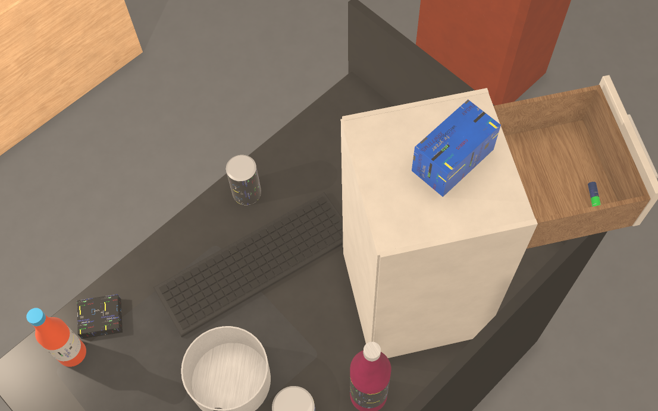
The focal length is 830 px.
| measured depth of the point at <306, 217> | 1.87 m |
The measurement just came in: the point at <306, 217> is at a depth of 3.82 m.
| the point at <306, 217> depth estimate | 3.82 m |
